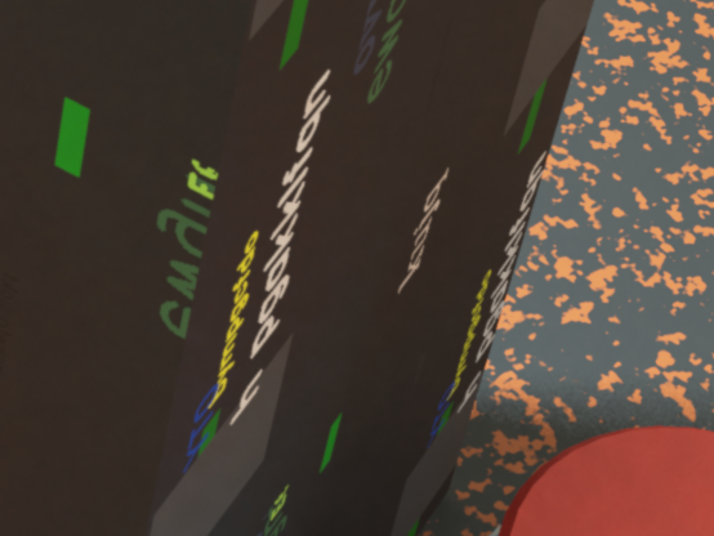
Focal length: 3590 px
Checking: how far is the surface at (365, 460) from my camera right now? 679 millimetres.
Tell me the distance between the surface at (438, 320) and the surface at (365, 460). 30 millimetres.
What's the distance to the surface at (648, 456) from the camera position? 644 millimetres.
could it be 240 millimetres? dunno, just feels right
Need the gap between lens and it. 644 millimetres.
